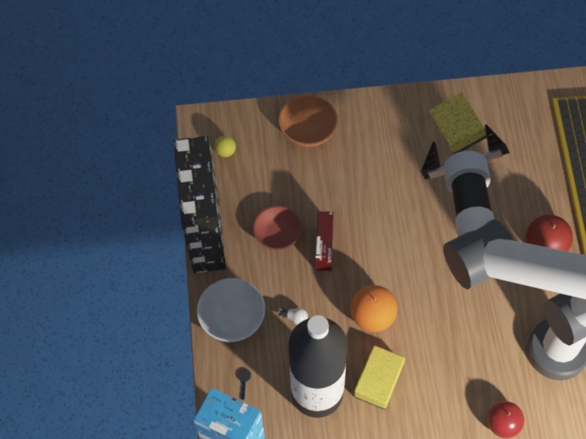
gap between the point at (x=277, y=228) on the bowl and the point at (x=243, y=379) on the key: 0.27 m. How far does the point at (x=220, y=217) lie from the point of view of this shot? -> About 1.82 m.
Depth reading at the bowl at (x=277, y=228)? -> About 1.82 m.
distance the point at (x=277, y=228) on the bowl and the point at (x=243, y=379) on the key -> 0.27 m.
